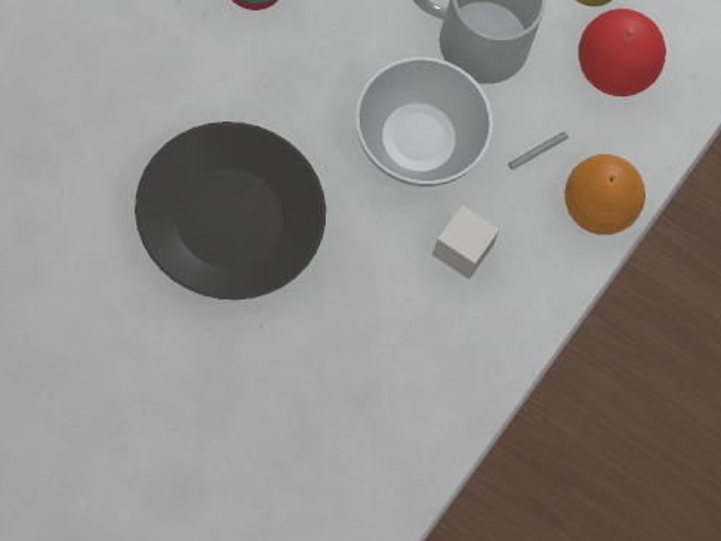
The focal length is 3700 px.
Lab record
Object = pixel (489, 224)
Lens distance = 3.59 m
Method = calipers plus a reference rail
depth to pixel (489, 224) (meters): 3.59
